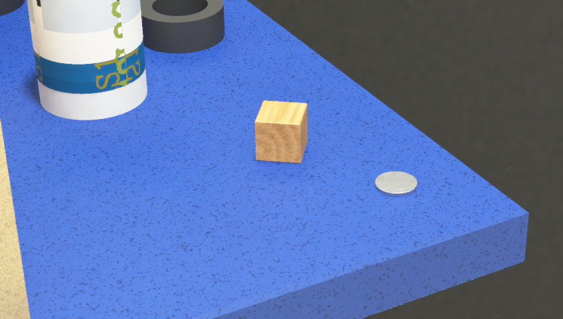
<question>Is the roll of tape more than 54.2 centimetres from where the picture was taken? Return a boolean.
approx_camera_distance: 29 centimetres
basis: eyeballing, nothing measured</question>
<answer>True.</answer>
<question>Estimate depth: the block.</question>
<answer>58.4 centimetres.</answer>
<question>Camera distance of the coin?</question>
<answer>57 centimetres.</answer>
